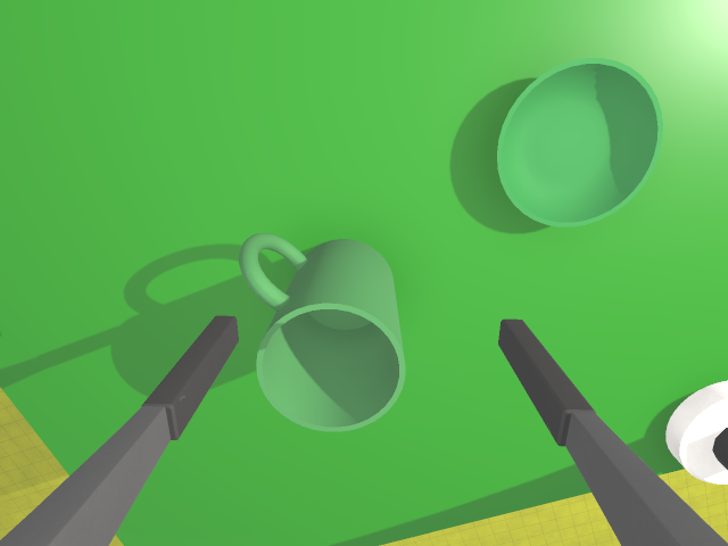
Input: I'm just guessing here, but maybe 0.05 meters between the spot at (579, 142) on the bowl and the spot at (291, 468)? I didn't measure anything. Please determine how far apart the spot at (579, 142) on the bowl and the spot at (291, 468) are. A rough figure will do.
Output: Roughly 0.34 meters.
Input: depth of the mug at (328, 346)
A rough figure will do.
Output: Roughly 0.29 meters.
